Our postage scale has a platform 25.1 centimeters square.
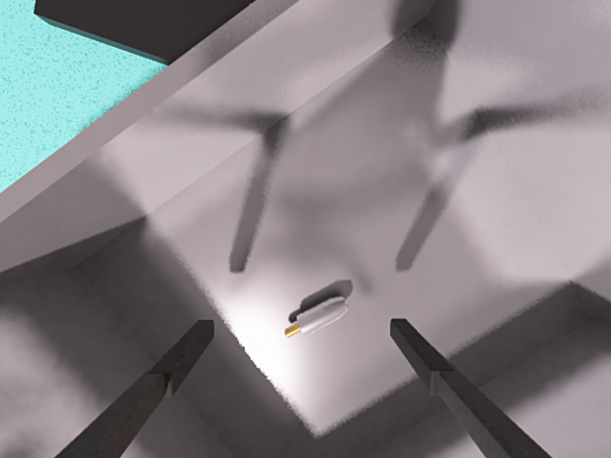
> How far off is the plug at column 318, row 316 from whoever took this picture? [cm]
12.6 centimeters from the camera.
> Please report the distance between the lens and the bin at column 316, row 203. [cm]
The camera is 13 centimeters from the bin at column 316, row 203.
